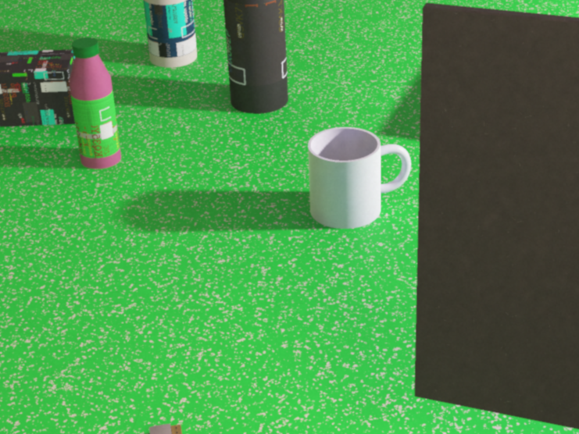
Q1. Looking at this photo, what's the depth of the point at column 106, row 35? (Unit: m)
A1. About 1.813 m

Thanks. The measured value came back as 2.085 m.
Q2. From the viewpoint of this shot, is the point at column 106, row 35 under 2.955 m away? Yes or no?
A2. Yes

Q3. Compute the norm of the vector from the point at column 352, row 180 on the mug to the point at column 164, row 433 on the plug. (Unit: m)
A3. About 0.437 m

